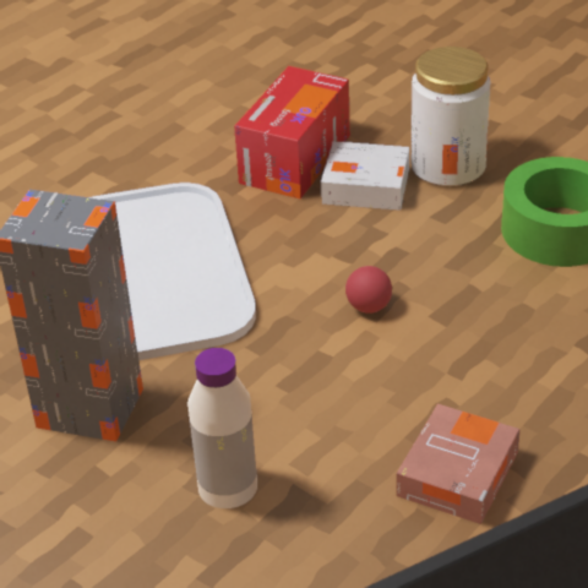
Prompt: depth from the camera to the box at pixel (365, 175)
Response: 142.6 cm

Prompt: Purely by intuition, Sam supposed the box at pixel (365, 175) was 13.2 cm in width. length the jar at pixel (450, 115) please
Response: 13.8 cm

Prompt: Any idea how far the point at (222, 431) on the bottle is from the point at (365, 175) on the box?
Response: 42.8 cm

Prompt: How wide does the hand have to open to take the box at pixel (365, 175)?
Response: 8.2 cm

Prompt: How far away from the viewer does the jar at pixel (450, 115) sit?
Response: 140 cm

